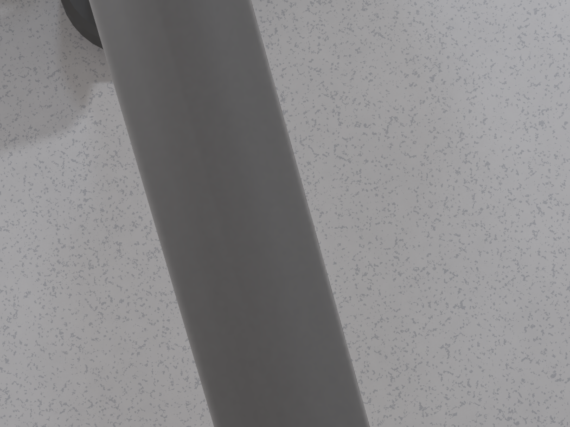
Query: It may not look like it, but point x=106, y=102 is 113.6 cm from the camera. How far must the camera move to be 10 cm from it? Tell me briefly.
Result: That comes to 103.6 cm.
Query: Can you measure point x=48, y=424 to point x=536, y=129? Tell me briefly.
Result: 26.9 cm
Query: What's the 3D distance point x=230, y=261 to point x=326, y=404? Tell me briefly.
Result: Straight line: 5 cm.
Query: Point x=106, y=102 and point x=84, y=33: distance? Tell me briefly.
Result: I get 3.5 cm.
